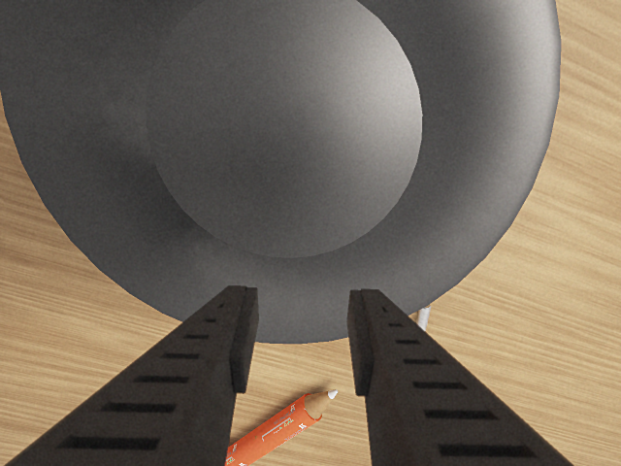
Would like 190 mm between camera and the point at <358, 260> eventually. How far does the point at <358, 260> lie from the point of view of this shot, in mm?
About 143 mm
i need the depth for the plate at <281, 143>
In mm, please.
About 123 mm
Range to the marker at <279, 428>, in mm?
About 189 mm
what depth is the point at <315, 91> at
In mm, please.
About 115 mm
